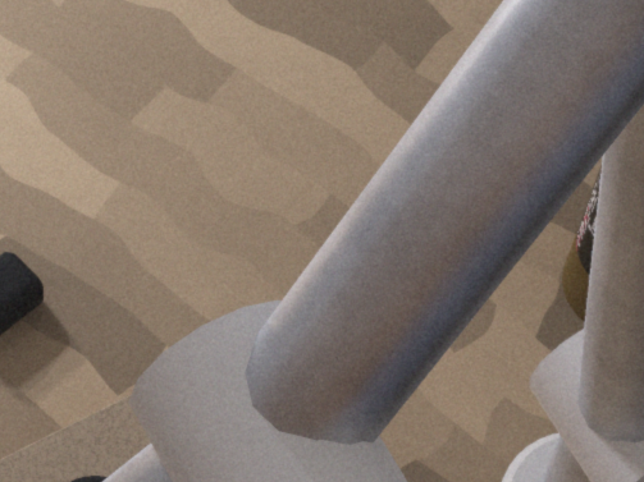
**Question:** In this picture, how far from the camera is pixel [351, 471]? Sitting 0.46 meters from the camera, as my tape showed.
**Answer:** 0.46 meters.

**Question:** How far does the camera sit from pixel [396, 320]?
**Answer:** 0.448 meters.

